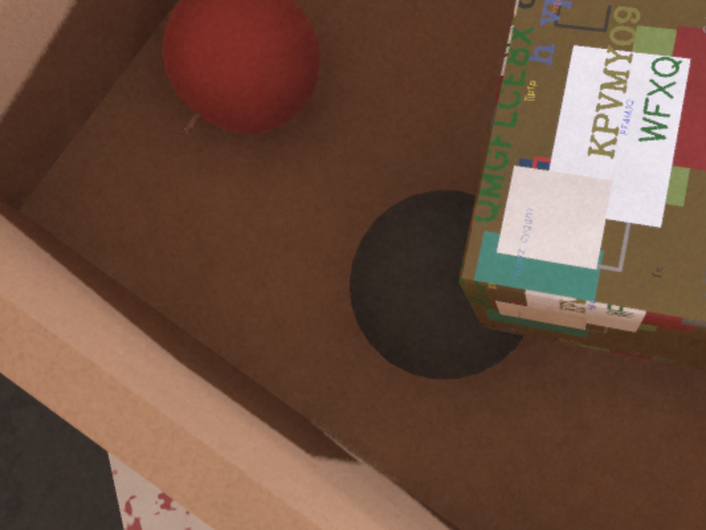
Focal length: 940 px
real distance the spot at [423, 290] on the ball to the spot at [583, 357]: 10.1 centimeters.
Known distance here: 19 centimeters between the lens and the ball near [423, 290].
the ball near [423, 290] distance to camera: 19 centimeters.
